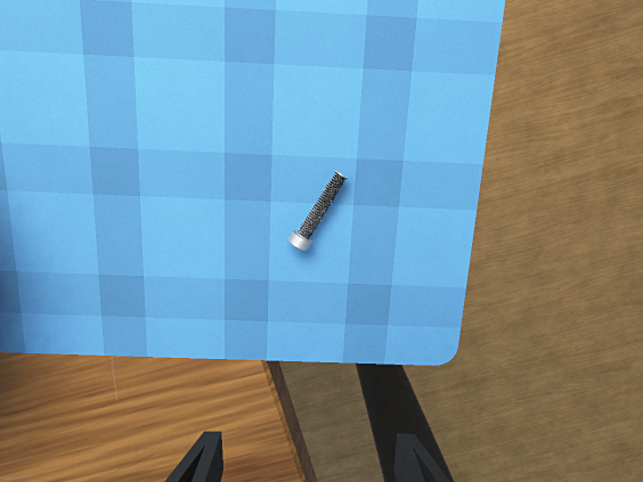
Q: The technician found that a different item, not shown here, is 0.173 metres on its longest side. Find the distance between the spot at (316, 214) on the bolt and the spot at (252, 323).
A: About 0.055 metres.
